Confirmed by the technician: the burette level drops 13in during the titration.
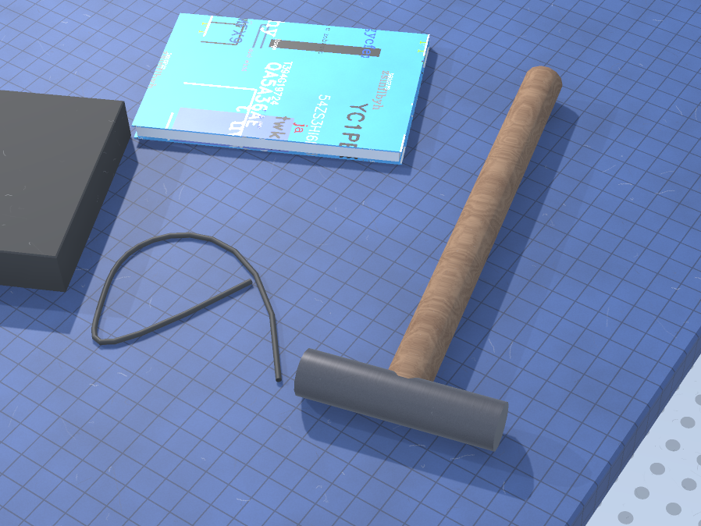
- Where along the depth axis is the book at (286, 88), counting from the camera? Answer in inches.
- 36.8in
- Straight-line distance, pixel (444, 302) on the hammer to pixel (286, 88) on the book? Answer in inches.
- 8.8in
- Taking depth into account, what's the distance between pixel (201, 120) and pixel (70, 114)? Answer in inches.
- 3.2in
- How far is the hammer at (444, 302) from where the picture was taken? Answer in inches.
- 30.9in
